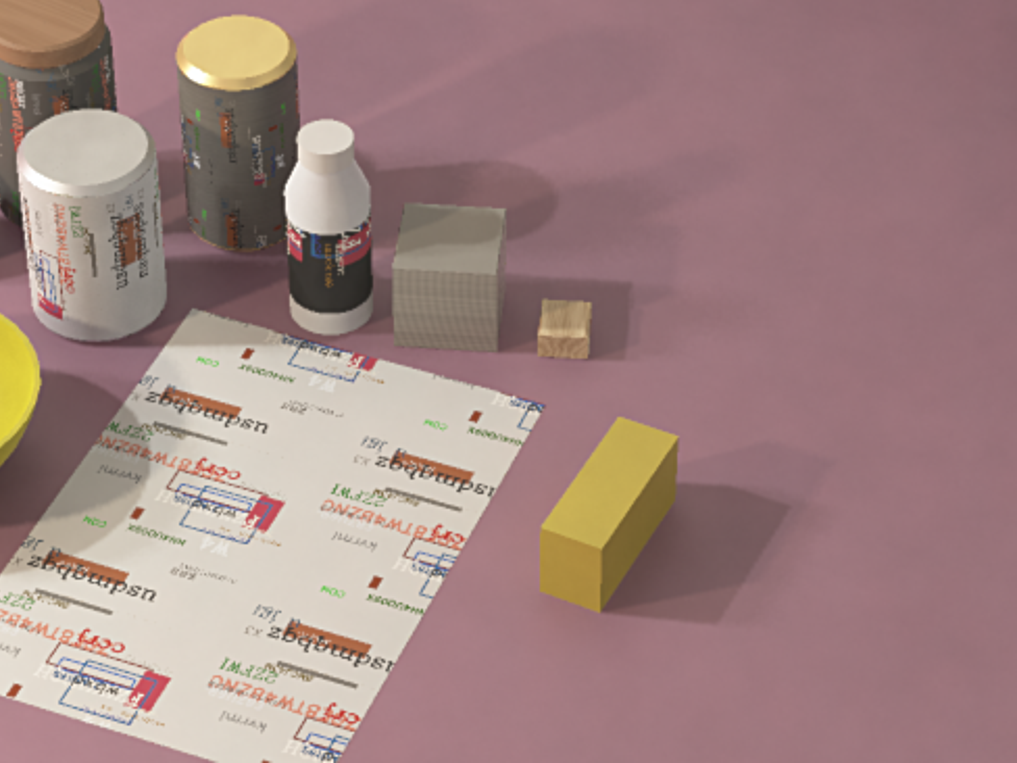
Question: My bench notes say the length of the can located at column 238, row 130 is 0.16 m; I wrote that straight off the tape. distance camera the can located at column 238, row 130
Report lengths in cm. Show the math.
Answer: True size ≈ 16.0 cm, as given
Endpoints: (235, 17), (245, 250)
Size in the image = √((245 − 235)² + (250 − 17)²) = 233 px
Focal length ≈ 3500 px
Distance = focal length × true size / size in the image = 3500 × 16.0 / 233 = 240.3 cm
